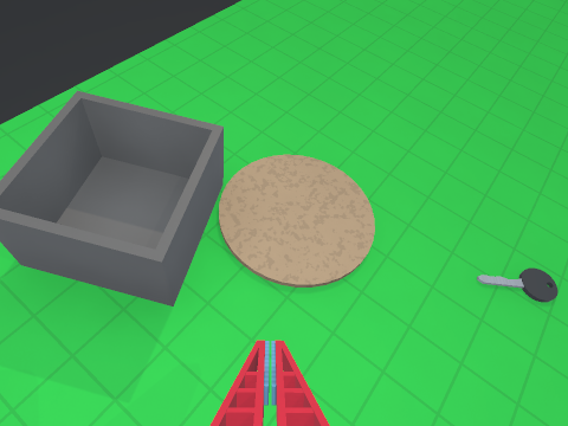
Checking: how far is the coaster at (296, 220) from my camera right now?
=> 0.256 m or so.
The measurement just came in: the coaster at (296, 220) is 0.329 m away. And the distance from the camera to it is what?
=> The stated value is 0.329 m.
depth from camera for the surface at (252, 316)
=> The depth is 0.282 m.
